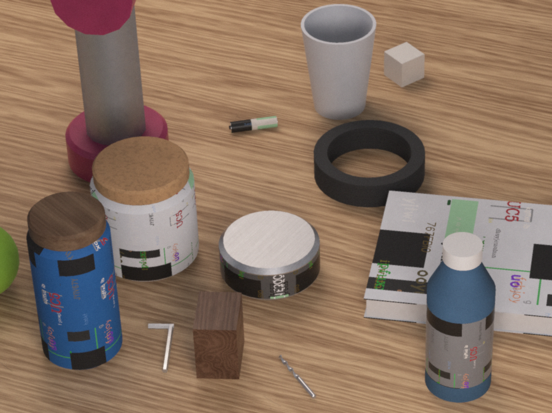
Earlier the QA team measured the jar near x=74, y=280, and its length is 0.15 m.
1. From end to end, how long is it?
0.15 m.
